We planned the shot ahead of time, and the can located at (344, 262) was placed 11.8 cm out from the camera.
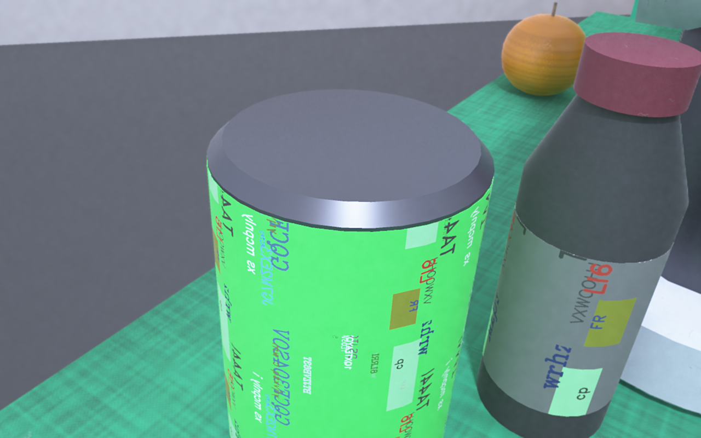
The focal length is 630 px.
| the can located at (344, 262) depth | 11.8 cm |
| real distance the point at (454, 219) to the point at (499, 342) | 7.4 cm |
